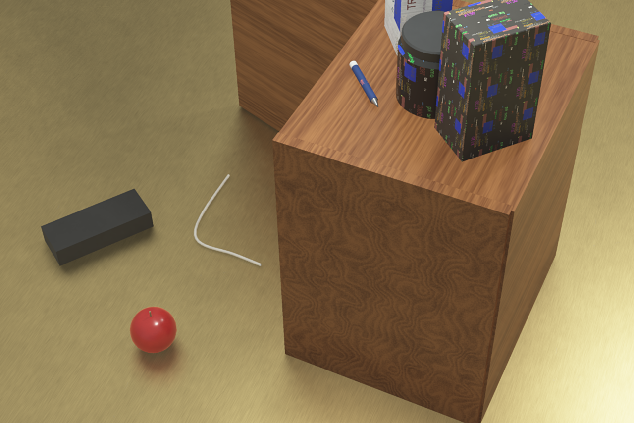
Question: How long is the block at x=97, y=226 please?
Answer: 16.1 centimetres

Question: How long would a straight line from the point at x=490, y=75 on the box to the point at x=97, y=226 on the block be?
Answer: 76 centimetres

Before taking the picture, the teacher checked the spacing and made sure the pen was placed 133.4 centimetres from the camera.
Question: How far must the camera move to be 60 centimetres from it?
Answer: 73.4 centimetres

